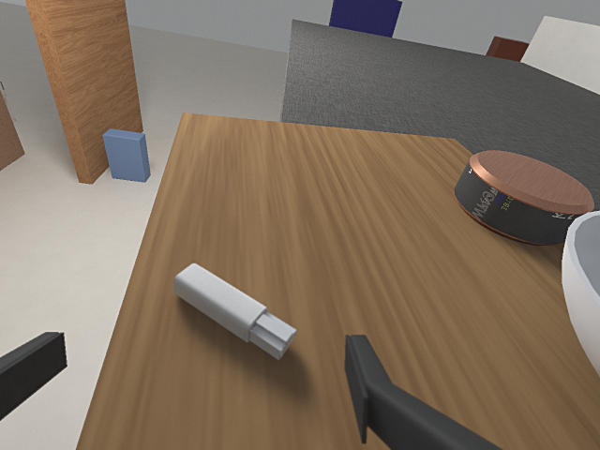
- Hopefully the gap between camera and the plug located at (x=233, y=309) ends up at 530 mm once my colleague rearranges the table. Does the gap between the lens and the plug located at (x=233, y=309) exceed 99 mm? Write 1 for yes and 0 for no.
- 1
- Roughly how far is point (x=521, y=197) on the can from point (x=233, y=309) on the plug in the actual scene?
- approx. 195 mm
